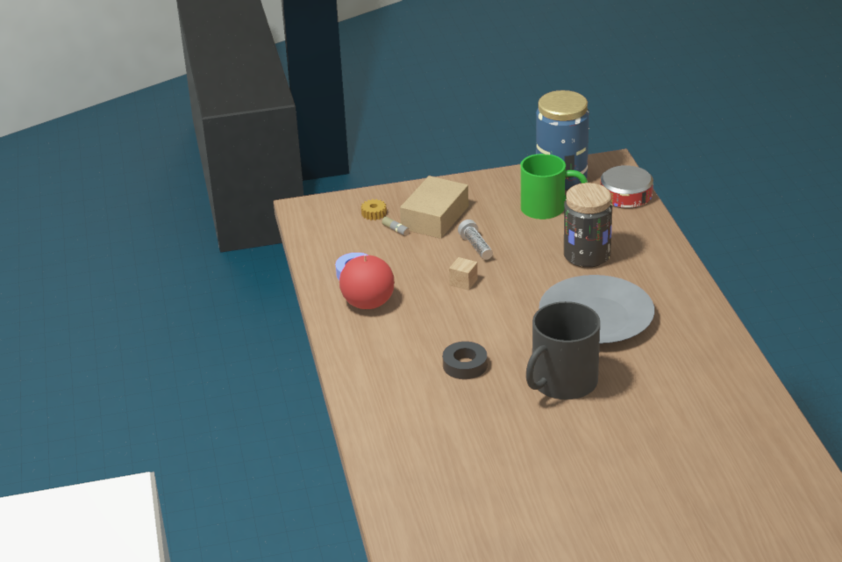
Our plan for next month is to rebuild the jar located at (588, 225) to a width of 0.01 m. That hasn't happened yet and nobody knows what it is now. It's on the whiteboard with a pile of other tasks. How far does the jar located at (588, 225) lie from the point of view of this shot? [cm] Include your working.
Actual size ~ 7.2 cm
Edges: (563, 225), (612, 226)
Size in pixels = sqrt((612 - 563)**2 + (226 - 225)**2) = 49 px
Focal length ~ 1540 px
Depth = focal length * actual size / size in pixels = 1540 * 7.2 / 49 = 226.3 cm
